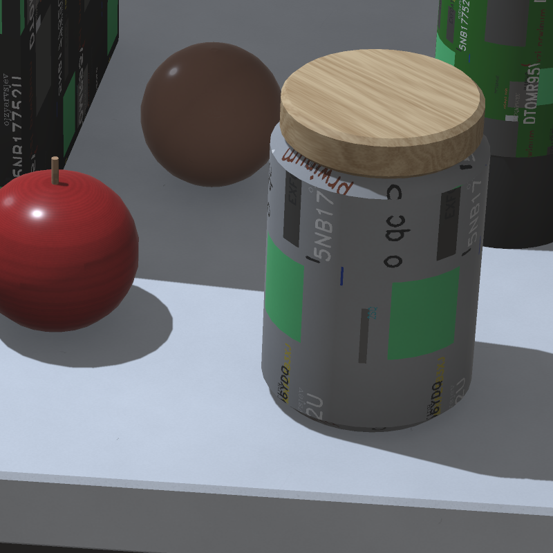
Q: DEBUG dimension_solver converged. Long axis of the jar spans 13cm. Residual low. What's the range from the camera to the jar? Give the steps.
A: True span ≈ 13.0 cm (given)
Edge pixels: (368, 432), (384, 49)
Span in pixels = √((384 − 368)² + (432 − 49)²) = 383 px
Focal length ≈ 2930 px
Depth = focal length × true span / span in pixels = 2930 × 13.0 / 383 = 99.5 cm
